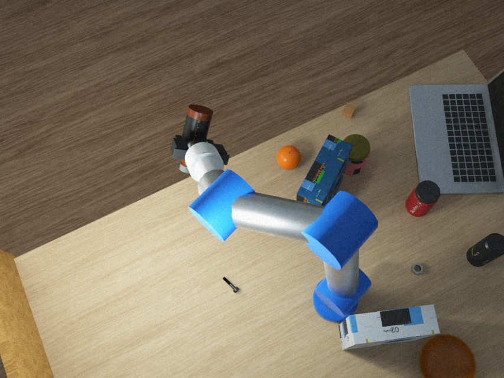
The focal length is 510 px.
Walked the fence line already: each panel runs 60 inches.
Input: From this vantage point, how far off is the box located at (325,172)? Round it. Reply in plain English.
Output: It's roughly 44 inches from the lens.
